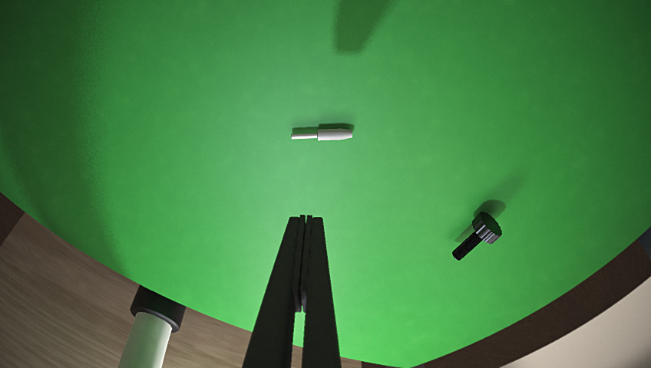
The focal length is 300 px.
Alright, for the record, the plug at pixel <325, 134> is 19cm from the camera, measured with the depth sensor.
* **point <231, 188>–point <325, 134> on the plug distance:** 9.2cm
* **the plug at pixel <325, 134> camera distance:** 19cm
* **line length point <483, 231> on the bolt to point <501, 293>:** 19.9cm
